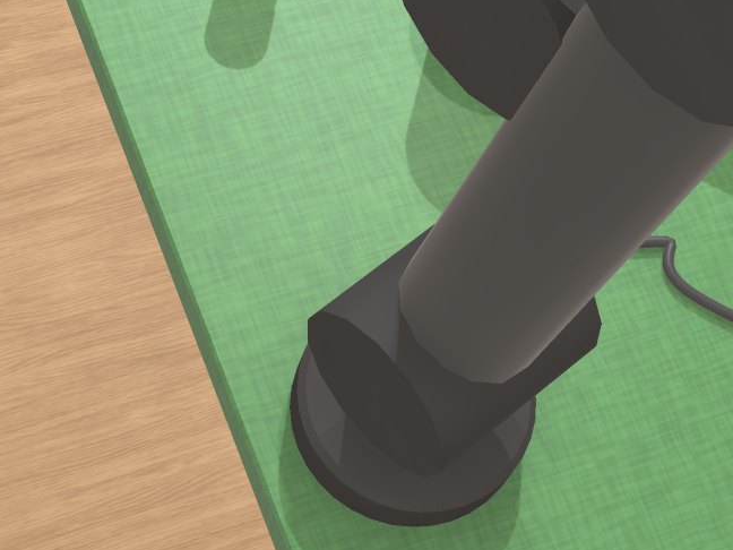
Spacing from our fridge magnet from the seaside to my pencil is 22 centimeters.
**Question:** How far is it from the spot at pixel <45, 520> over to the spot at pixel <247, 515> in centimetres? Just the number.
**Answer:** 18.8

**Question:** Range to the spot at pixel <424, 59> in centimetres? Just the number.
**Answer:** 128.3

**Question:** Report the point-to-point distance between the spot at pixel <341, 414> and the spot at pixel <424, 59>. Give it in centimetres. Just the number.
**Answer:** 24.2

